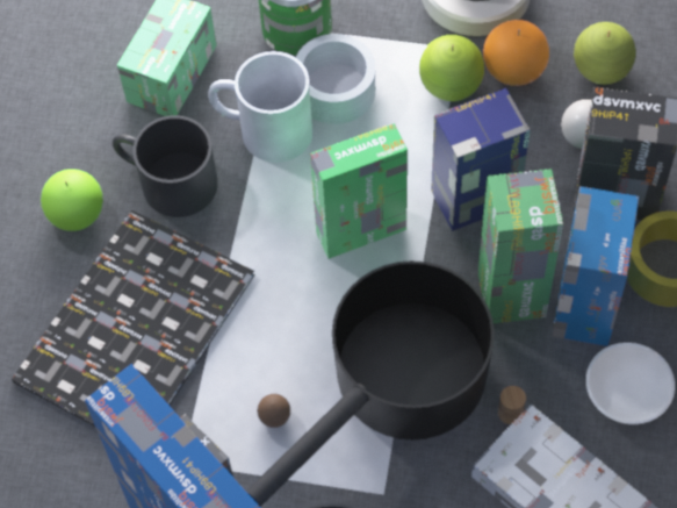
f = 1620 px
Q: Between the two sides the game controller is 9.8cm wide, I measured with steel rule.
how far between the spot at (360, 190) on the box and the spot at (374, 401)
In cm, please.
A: Around 23 cm.
